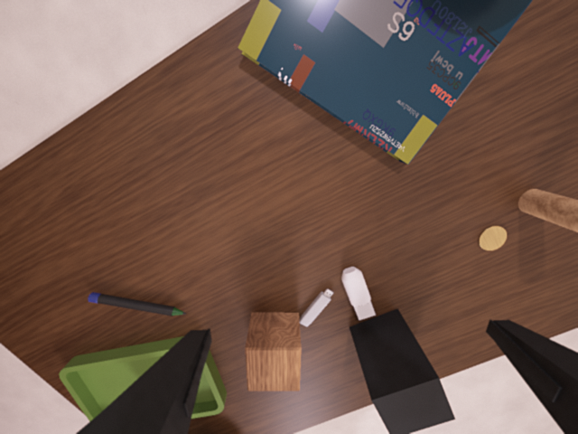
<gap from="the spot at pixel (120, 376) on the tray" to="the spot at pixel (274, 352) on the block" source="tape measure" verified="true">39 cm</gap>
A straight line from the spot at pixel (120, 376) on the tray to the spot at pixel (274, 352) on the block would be 39 cm long.
